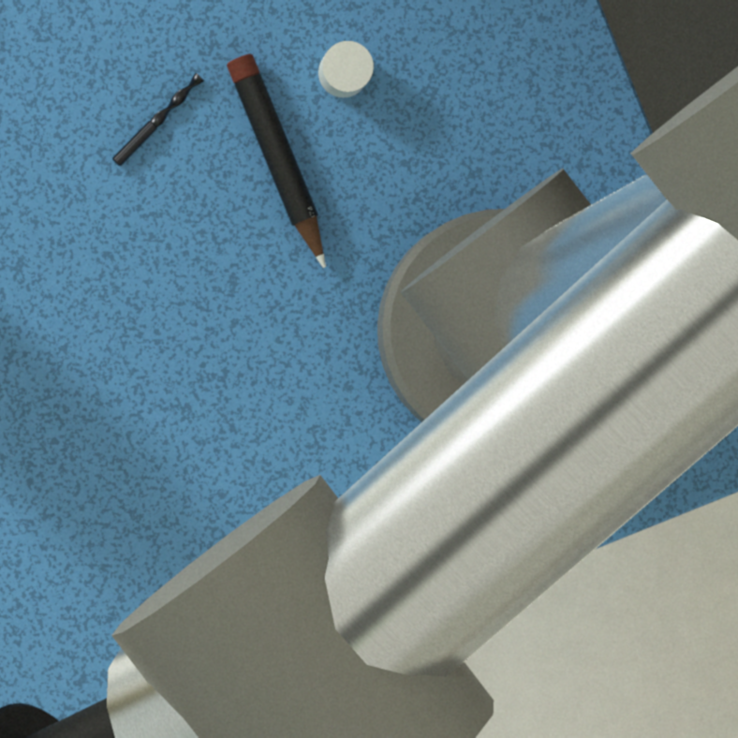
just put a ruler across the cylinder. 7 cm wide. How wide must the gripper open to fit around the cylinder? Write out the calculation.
Actual size ~ 7.0 cm (as stated)
No estimate is needed, so the answer is 7.0 cm.
